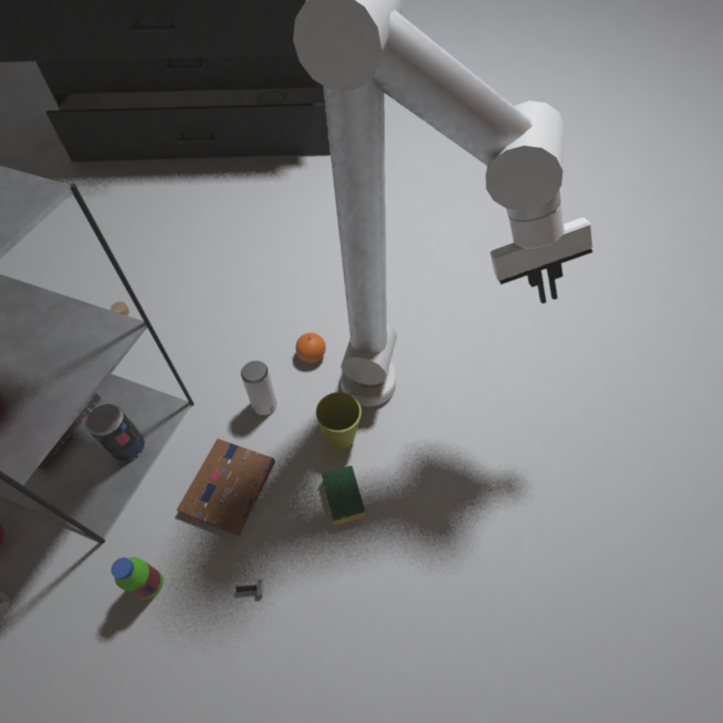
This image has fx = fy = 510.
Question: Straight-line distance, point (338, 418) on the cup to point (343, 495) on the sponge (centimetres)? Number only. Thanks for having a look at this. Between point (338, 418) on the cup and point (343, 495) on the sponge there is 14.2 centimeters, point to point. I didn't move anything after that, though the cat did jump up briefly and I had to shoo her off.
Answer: 14.2

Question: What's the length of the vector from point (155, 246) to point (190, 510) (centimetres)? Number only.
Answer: 63.5

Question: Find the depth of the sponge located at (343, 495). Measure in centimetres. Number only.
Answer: 78.5

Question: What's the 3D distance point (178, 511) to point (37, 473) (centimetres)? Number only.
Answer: 25.1

